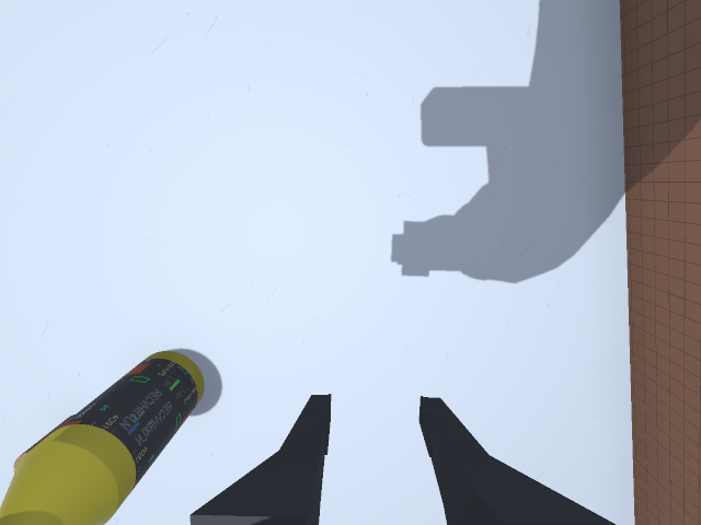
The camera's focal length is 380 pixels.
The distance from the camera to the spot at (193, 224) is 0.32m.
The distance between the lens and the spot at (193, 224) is 0.32m.
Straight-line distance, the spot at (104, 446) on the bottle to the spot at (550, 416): 0.35m.
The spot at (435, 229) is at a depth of 0.31m.
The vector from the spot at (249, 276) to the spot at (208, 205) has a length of 0.07m.
